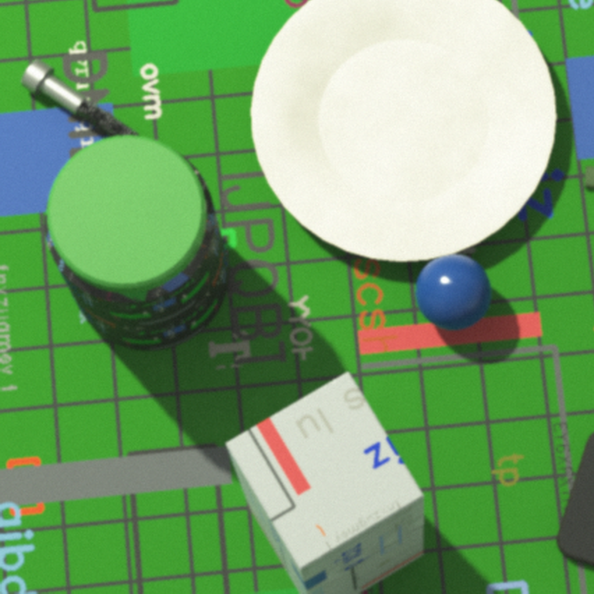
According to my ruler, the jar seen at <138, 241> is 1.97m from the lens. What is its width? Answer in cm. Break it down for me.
Distance from the camera ≈ 197.0 cm, as given
Edges: (64, 280), (212, 205)
Size in the image = √((212 − 64)² + (280 − 205)²) = 166 px
Focal length ≈ 2760 px
Physical size = distance from the camera × size in the image ÷ focal length = 197.0 × 166 ÷ 2760 = 11.8 cm
